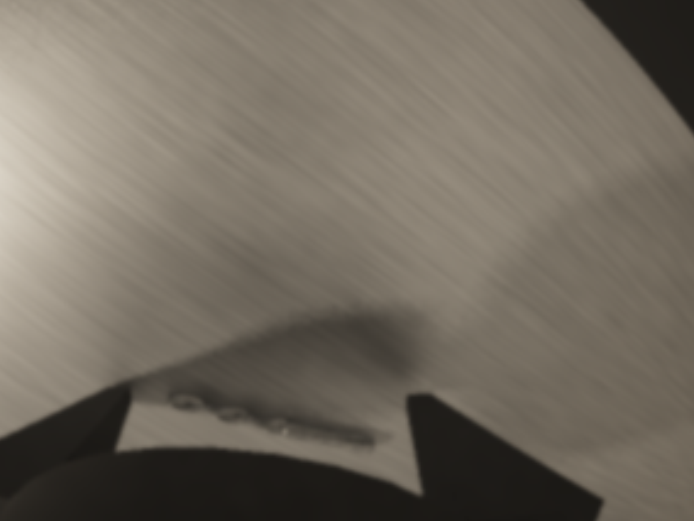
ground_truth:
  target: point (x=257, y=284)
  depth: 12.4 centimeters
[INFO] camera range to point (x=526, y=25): 11.2 centimeters.
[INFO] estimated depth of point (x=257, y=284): 12.4 centimeters.
